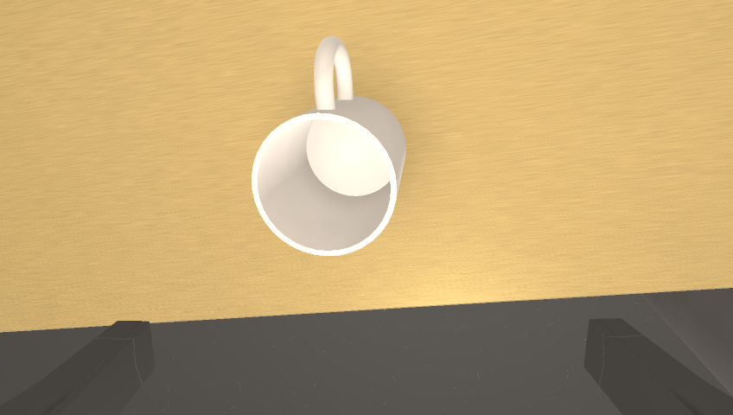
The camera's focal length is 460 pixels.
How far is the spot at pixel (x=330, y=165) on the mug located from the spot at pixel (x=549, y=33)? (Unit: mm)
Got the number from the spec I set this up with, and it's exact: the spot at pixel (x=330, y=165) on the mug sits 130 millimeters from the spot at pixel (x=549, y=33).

130 millimeters.

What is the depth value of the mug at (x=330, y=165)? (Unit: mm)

257 millimeters.

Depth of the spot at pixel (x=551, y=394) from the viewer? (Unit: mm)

1036 millimeters.

